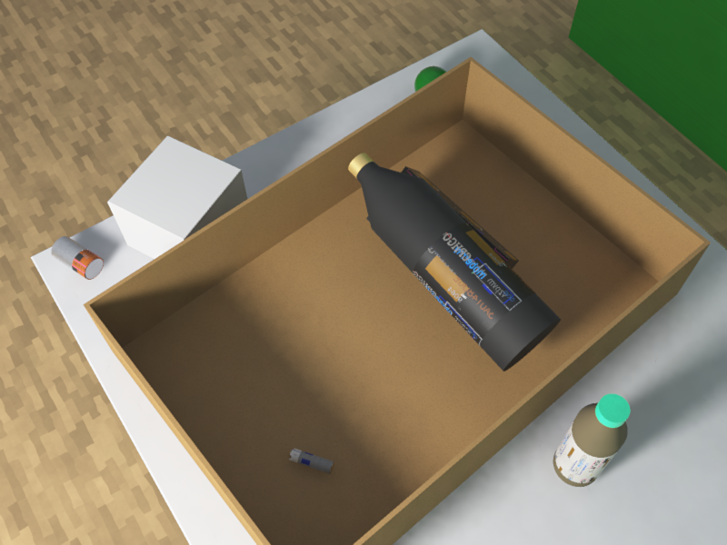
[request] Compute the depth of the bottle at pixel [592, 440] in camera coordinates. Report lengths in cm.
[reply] 80.1 cm
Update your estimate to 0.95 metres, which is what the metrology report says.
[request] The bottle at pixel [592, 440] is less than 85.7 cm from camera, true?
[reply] No
